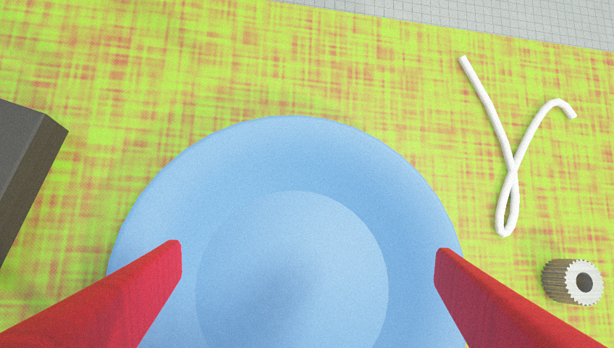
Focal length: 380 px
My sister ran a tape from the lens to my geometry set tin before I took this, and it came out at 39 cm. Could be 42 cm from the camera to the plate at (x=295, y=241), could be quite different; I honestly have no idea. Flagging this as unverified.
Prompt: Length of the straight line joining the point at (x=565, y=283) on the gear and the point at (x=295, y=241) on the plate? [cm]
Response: ~19.3 cm

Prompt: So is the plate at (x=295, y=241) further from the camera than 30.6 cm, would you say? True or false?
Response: False

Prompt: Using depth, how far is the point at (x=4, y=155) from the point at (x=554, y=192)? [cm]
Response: ~38 cm

